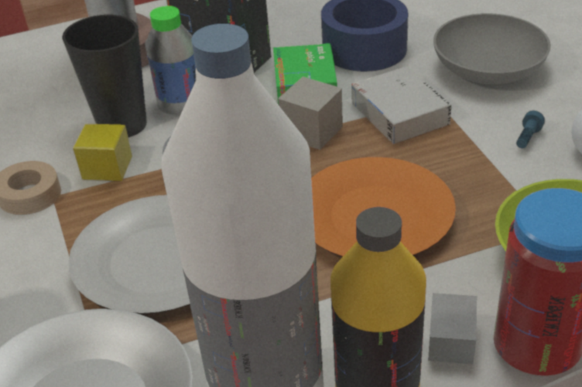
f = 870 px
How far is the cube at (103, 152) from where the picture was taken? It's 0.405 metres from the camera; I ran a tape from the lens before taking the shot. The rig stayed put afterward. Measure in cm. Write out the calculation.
Distance from the camera = 40.5 cm (your figure)
Answer: 40.5 cm
